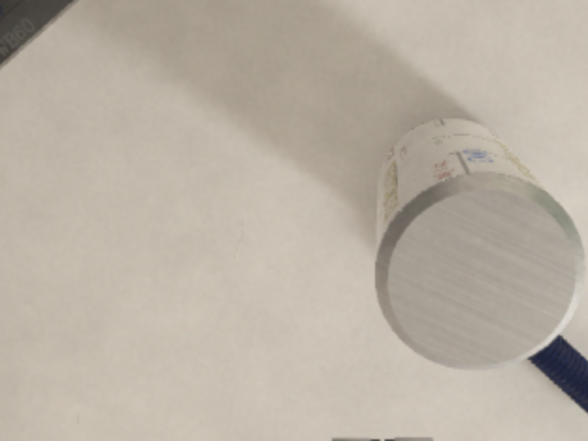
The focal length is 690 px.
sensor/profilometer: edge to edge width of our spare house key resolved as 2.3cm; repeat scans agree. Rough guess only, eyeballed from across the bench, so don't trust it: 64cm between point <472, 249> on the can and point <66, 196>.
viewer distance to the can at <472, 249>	20.5cm
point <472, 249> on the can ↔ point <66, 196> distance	21.7cm
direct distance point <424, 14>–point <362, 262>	11.9cm
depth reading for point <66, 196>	34.9cm
